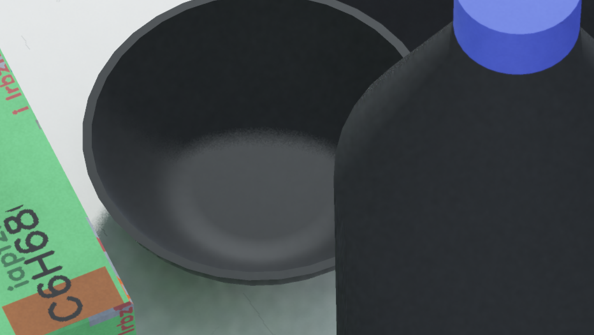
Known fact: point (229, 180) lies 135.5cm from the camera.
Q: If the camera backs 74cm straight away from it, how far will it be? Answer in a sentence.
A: Going by the figure you gave, it's 209.5cm.
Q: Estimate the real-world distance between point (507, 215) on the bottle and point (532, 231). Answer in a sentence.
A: Point (507, 215) on the bottle and point (532, 231) are 0.8cm apart.
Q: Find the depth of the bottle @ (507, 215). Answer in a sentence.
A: Seen from the camera, the bottle @ (507, 215) lies at a depth of 101.1cm.
